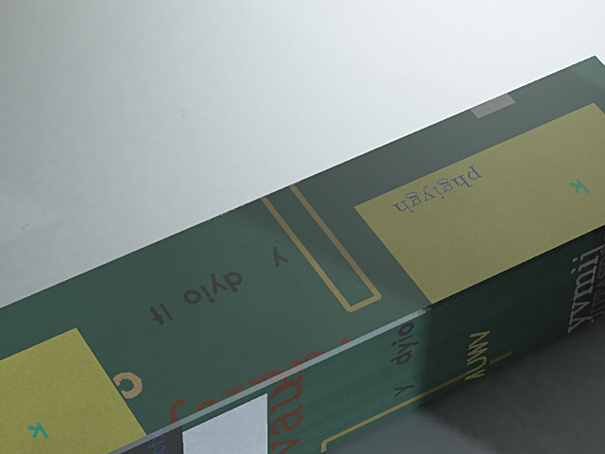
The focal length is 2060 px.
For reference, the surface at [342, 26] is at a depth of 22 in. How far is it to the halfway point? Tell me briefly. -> That would be 11 in.
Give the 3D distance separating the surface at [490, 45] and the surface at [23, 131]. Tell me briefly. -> I get 5 in.
